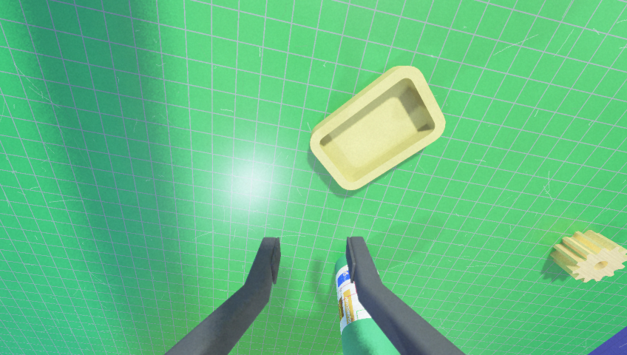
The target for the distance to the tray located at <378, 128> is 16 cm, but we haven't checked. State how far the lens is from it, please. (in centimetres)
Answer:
18.1
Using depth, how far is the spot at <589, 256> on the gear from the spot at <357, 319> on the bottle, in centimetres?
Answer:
23.3
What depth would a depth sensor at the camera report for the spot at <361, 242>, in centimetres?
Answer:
11.4
